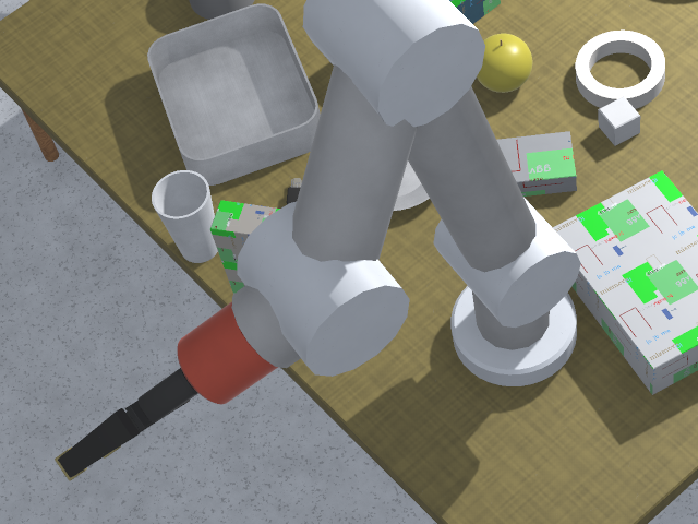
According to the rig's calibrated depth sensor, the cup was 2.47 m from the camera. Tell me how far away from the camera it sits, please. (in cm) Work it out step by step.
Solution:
Depth: about 247.0 cm (from the question)
There's nothing to calculate: the depth is 247.0 cm.
